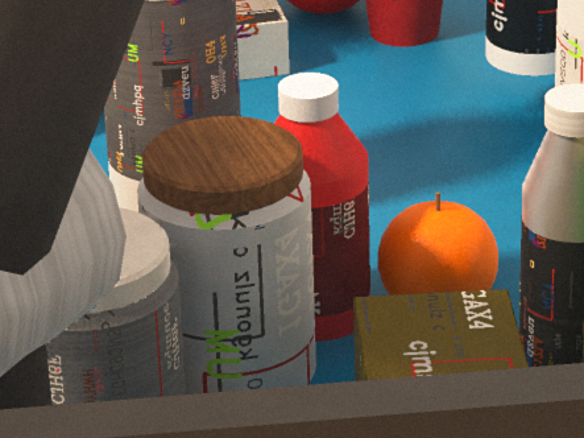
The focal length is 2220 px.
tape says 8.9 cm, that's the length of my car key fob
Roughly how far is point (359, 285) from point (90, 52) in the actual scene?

approximately 43.2 cm

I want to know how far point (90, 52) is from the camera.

approximately 73.9 cm

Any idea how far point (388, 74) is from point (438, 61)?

approximately 3.7 cm

